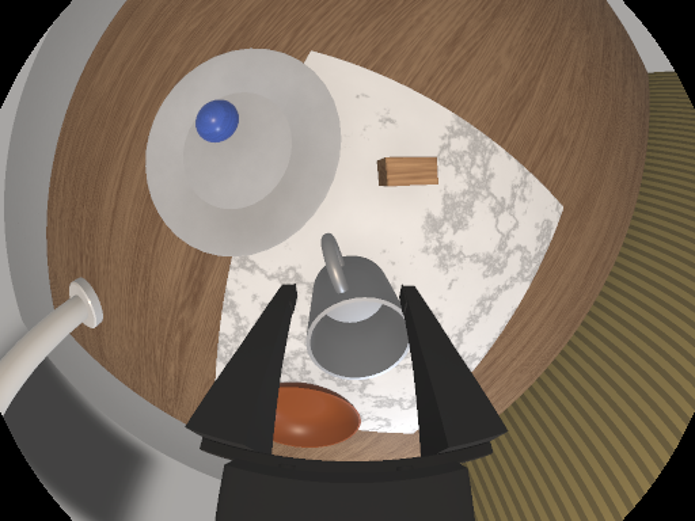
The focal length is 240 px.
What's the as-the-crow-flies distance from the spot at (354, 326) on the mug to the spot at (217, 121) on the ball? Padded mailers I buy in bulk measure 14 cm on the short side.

Around 23.6 cm.

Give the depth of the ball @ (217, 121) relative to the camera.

The depth is 14.5 cm.

